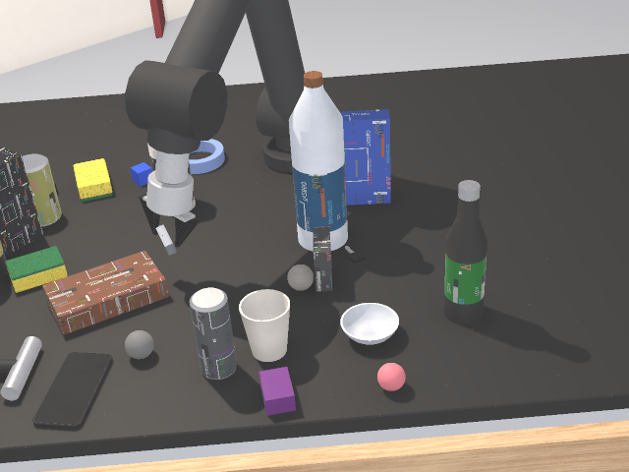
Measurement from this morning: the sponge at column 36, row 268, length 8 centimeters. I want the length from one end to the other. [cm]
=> 8 centimeters.
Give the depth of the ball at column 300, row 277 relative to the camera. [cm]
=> Roughly 130 centimeters.
